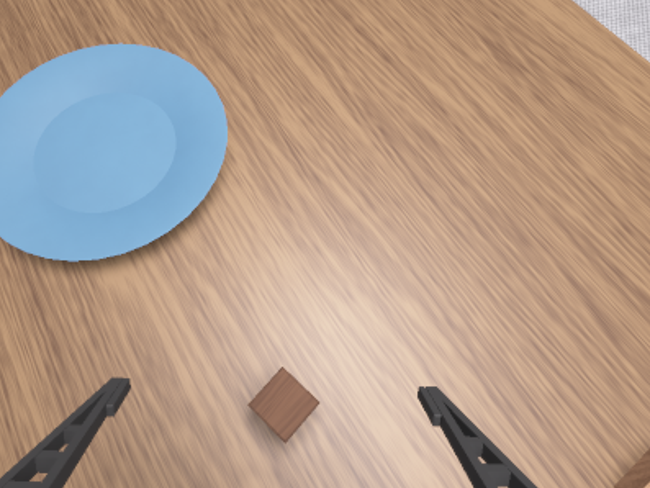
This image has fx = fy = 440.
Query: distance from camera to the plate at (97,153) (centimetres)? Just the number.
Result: 34.6
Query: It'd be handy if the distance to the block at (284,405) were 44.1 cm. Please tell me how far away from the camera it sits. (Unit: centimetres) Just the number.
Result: 25.7
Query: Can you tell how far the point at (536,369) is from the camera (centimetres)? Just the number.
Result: 31
